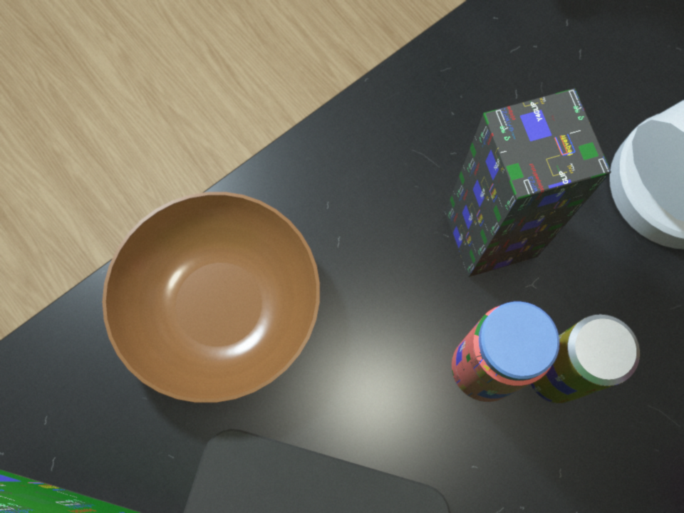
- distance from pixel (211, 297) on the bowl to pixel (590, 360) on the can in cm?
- About 33.9 centimetres
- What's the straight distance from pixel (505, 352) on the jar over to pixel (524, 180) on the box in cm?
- About 12.5 centimetres
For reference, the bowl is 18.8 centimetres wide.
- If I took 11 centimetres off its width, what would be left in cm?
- 7.8 centimetres
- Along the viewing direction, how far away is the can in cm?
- About 55.2 centimetres
